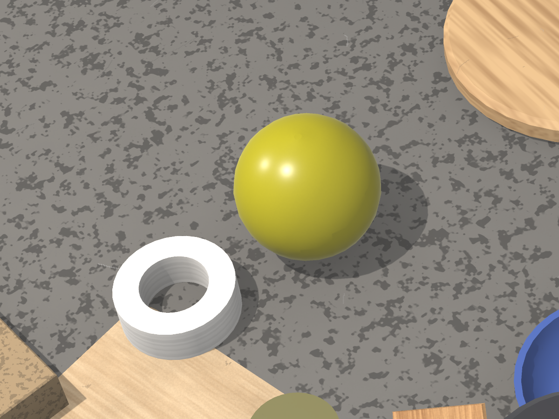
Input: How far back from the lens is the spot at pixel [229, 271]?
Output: about 726 mm
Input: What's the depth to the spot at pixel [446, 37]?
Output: about 815 mm
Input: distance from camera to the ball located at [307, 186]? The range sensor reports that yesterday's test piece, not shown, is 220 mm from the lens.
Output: about 700 mm
